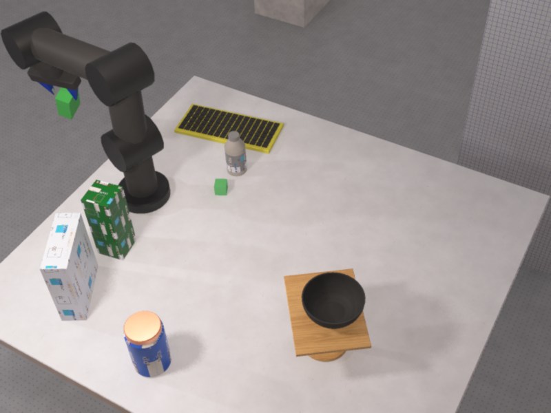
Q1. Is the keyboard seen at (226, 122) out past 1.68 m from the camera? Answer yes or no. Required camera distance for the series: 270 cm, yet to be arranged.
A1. yes

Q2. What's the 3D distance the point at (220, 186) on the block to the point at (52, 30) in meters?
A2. I get 0.58 m.

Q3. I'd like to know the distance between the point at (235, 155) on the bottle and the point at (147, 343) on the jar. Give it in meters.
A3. That's roughly 0.65 m.

